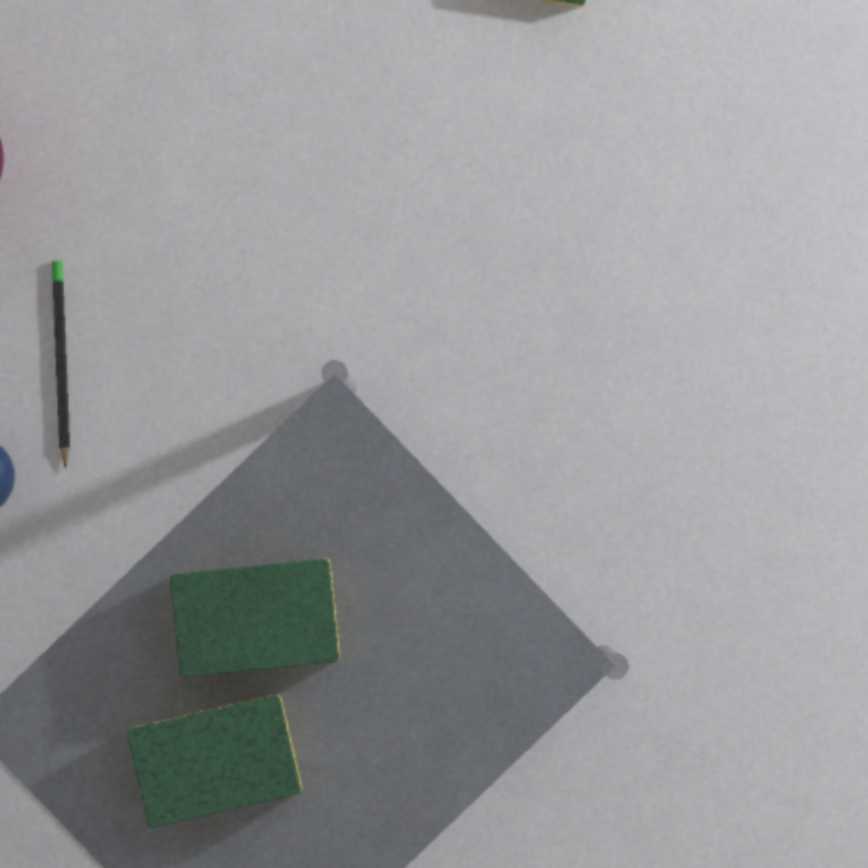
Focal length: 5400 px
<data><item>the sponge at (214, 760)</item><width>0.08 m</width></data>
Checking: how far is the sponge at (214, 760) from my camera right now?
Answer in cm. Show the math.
Actual size: about 8.0 cm (your figure)
Opposite edges: (203, 710), (226, 810)
Size in the image = sqrt((226 - 203)^2 + (810 - 710)^2) = 103 px
Depth = focal length * actual size / size in the image = 5400 * 8.0 / 103 = 419.4 cm
